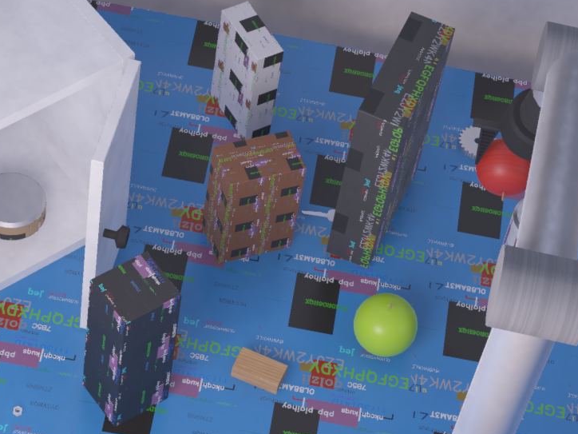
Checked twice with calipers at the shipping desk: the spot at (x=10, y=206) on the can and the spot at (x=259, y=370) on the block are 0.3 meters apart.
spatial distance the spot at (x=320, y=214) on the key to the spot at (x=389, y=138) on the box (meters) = 0.2
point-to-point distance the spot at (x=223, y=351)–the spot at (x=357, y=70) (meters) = 0.4
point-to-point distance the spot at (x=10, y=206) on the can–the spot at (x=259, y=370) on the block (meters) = 0.3
